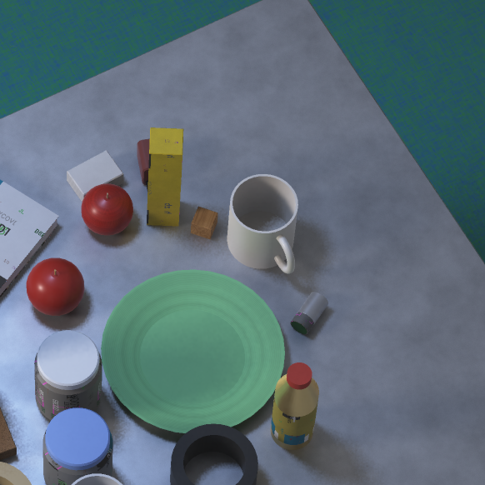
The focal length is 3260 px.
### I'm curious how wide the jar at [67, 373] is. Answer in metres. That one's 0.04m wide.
0.04m.

